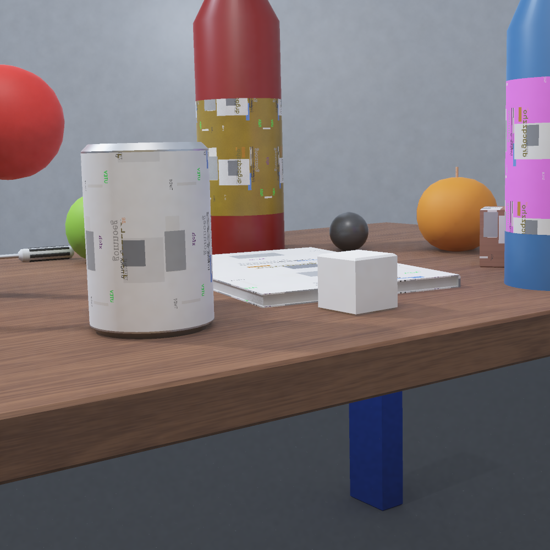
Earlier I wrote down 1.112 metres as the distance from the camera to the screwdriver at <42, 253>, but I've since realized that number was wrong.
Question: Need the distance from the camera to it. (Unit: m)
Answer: 0.901

